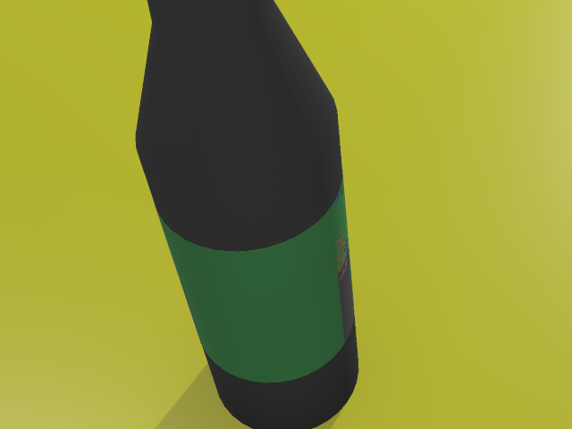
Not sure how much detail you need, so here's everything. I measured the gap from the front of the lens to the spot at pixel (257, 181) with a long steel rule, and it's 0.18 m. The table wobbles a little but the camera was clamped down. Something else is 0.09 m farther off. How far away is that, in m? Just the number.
0.27
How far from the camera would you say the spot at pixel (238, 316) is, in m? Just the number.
0.22
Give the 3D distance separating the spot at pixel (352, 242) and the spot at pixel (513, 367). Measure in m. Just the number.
0.07
